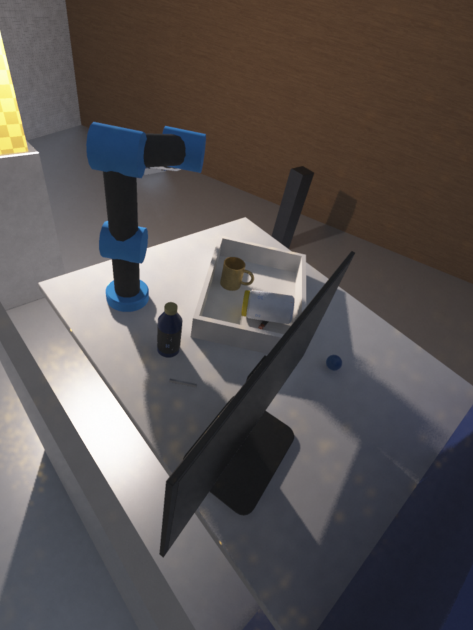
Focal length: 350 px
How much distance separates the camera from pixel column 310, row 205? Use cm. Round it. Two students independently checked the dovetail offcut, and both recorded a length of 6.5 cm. 336 cm
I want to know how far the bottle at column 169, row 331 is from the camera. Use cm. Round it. 82 cm
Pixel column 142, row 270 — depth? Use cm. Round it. 111 cm
